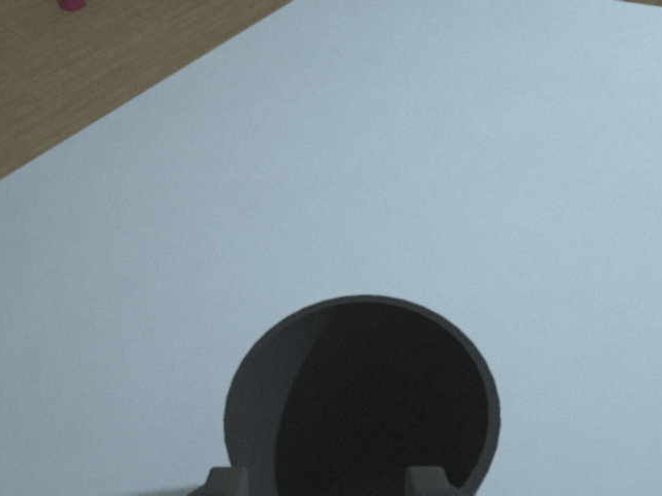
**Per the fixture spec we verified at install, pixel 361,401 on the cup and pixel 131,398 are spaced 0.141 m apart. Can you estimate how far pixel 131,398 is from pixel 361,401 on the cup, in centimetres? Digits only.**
14.1

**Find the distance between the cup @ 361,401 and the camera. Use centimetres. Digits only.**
23

